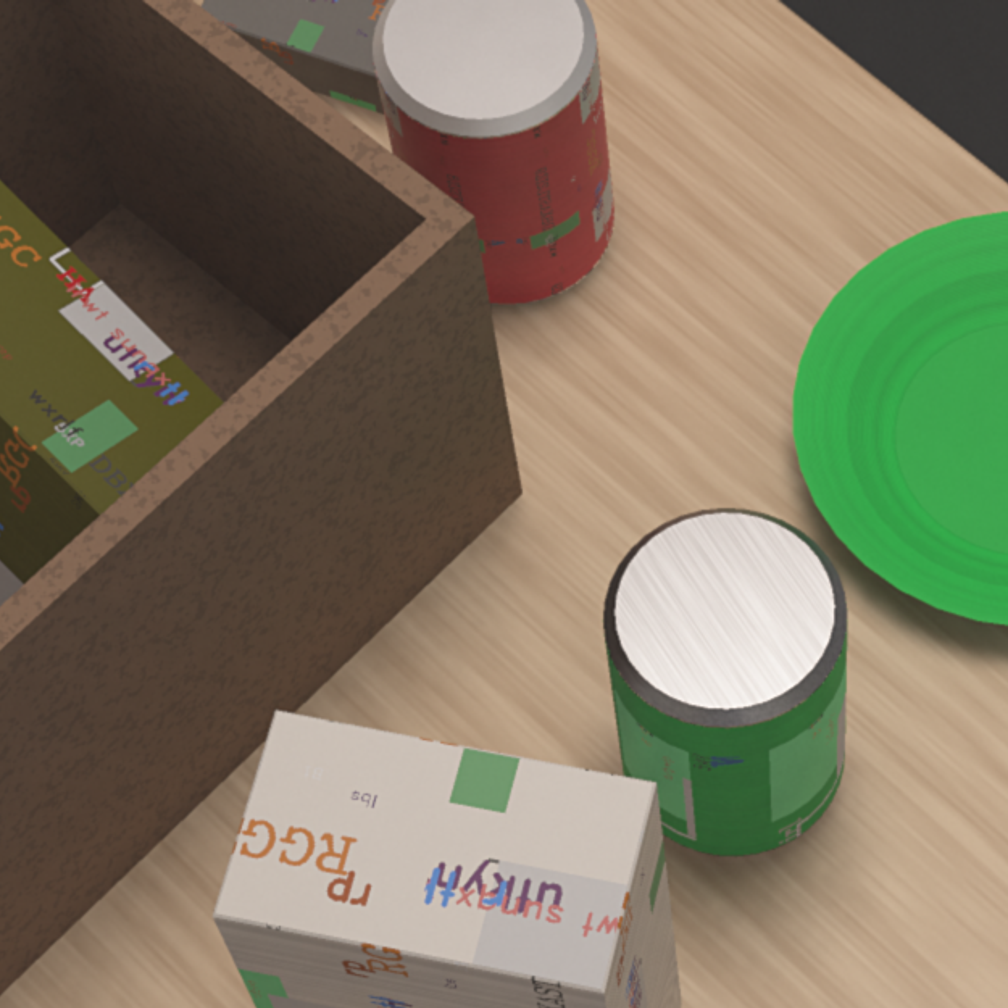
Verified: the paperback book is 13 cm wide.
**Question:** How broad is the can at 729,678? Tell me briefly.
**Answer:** The span of the can at 729,678 from edge to edge is 7.1 cm.

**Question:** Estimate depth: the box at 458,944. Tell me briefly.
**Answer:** Along the camera's viewing axis, the box at 458,944 is 83.3 cm out.

